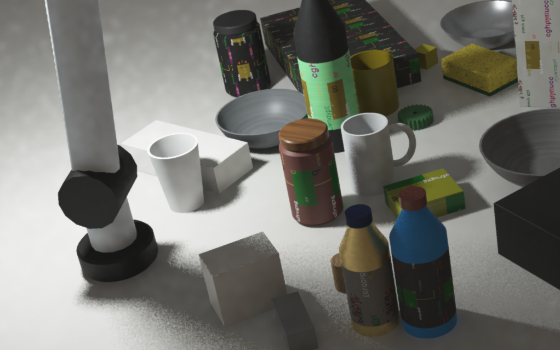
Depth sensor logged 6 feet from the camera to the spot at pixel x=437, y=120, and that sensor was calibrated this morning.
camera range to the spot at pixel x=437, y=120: 6 feet
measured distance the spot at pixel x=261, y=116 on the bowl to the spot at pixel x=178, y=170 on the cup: 1 foot
